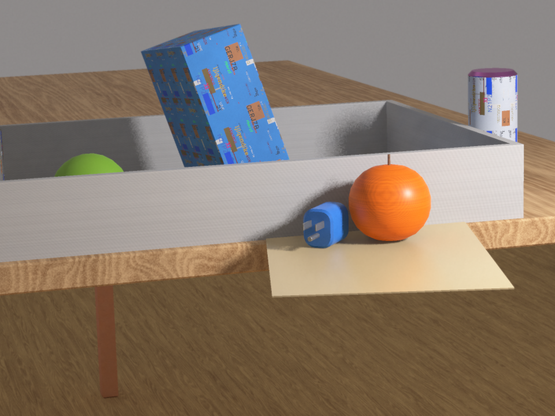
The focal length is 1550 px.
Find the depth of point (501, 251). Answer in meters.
4.98 meters

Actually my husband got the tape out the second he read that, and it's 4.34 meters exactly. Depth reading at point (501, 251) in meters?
4.34 meters

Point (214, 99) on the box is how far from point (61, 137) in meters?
0.31 meters

